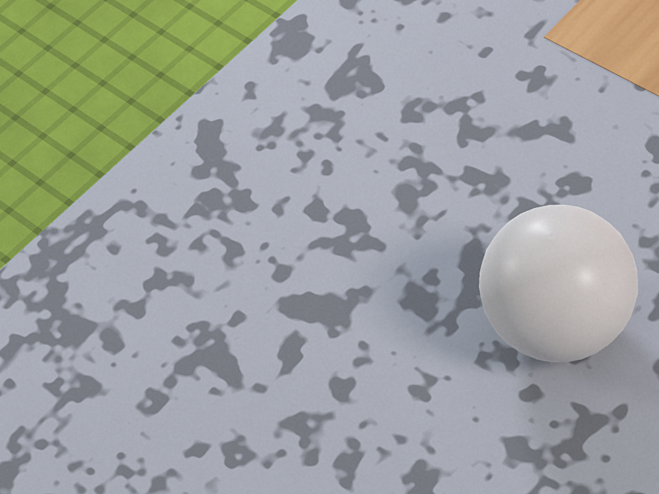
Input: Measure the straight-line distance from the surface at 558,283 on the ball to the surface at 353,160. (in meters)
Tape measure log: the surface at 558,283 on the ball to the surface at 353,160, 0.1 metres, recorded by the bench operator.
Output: 0.1 metres.
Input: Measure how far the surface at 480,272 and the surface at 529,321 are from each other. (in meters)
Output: Around 0.022 metres.
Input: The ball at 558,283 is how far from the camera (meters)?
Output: Around 0.5 metres.
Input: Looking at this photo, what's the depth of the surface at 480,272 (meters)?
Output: Around 0.52 metres.
